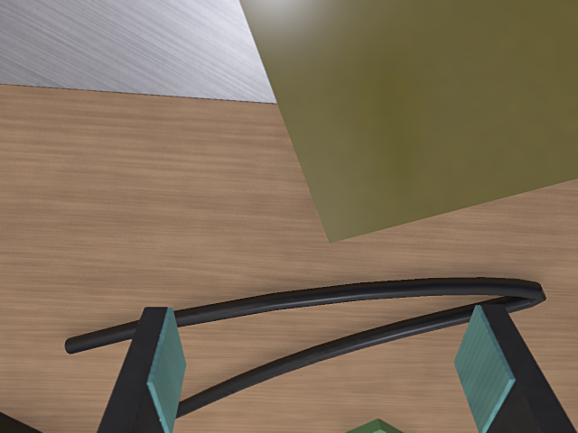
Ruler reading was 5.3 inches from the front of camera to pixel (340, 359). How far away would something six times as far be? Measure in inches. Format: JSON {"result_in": 31.8}
